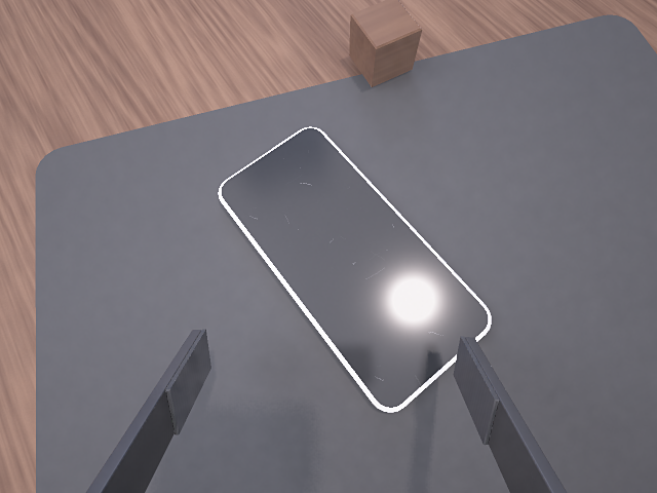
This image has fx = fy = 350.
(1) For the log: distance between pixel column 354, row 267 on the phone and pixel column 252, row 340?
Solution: Approximately 6 centimeters.
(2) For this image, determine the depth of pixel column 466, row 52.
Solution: Around 21.7 centimeters.
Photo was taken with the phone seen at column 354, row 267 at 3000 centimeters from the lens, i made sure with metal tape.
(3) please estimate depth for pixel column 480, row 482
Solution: Around 14.5 centimeters.
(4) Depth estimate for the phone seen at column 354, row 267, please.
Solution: 3000 centimeters can't be right. It looks like about 16.7 centimeters.
